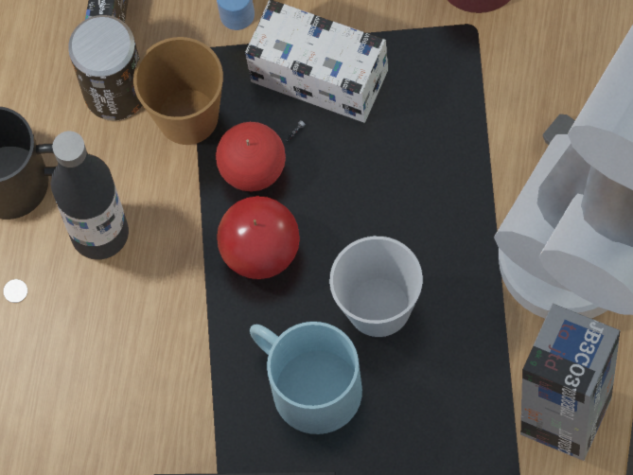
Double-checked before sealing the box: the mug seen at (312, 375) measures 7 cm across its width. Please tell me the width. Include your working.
True size ≈ 7.0 cm (as stated)
No estimate is needed, so the answer is 7.0 cm.
